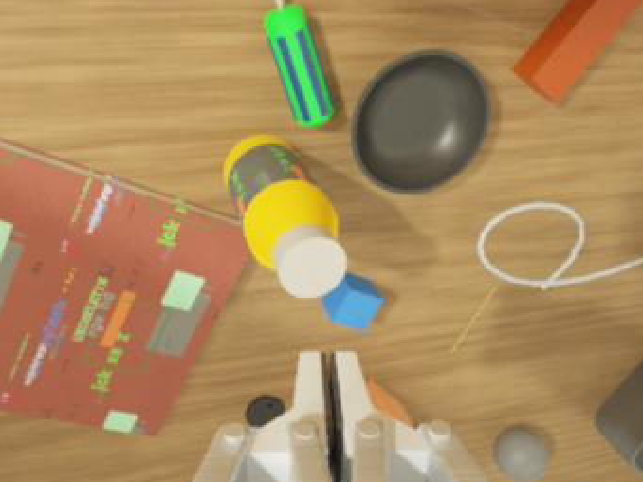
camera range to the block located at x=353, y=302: 0.391m
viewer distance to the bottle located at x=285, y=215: 0.274m
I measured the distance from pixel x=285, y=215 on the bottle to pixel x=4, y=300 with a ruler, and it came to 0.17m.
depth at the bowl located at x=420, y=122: 0.357m
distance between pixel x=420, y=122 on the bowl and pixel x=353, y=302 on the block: 0.114m
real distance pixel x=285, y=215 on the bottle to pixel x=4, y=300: 0.17m
